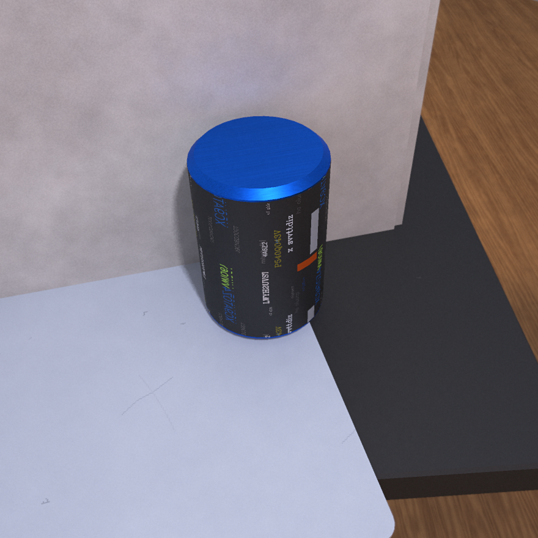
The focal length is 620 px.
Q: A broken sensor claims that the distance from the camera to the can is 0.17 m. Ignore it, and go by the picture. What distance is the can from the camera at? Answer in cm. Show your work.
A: Actual span ≈ 7.0 cm
Endpoints: (196, 235), (327, 218)
Apparent span = √((327 − 196)² + (235 − 218)²) = 132 px
Distance = focal length × actual span ÷ apparent span = 620 × 7.0 ÷ 132 = 32.9 cm
